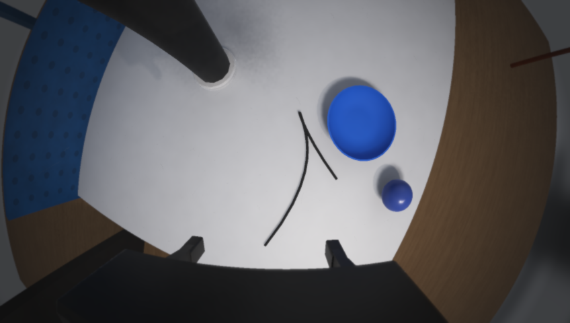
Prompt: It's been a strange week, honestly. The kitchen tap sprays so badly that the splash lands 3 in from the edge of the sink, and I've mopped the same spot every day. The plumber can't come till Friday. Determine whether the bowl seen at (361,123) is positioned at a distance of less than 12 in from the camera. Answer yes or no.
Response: no

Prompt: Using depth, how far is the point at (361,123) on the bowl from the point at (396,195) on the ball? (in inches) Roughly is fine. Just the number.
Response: 6

